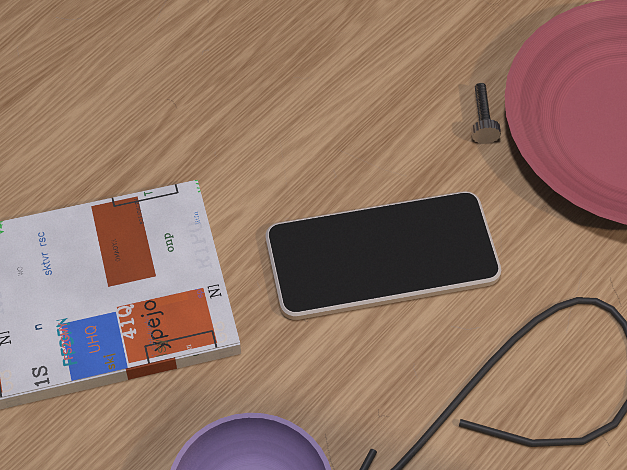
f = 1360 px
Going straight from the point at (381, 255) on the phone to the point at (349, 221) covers 31 mm.
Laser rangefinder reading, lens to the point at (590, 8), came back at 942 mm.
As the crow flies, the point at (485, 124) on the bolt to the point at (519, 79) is 43 mm.
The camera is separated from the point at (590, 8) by 942 mm.
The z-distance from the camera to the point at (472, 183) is 897 mm.
